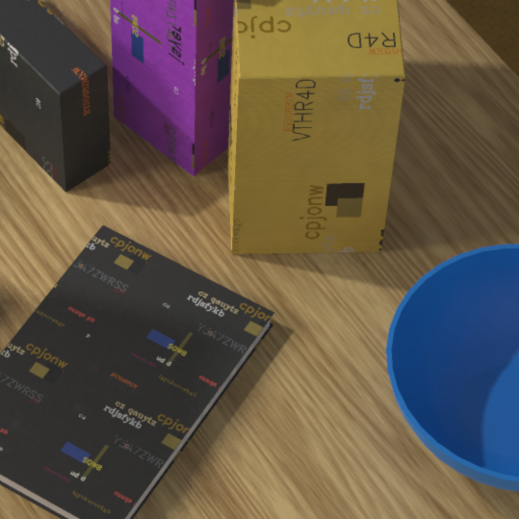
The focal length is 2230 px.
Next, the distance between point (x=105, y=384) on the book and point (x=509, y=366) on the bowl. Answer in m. Around 0.24 m
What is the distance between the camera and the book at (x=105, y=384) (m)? Around 1.28 m
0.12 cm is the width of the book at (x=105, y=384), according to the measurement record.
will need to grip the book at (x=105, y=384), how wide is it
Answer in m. It looks closer to 0.12 m, so I'd double-check that 0.12 cm.
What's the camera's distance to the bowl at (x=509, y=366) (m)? Around 1.3 m
